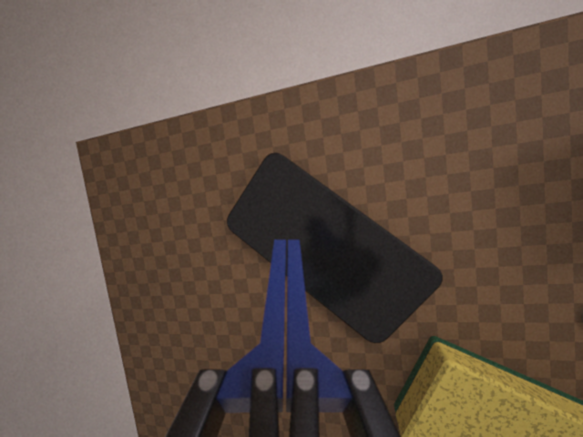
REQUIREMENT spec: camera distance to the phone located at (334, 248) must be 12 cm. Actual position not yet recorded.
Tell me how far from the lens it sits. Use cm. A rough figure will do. Close to 16 cm.
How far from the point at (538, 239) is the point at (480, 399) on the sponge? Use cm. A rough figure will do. Close to 10 cm.
